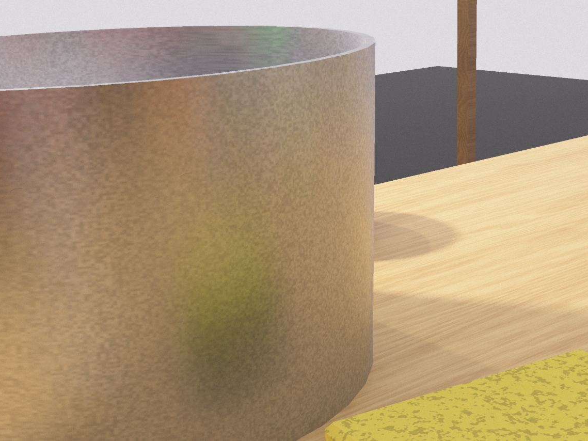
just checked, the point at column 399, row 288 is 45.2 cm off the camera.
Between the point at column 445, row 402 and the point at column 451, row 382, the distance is 9.7 cm.
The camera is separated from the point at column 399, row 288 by 45.2 cm.
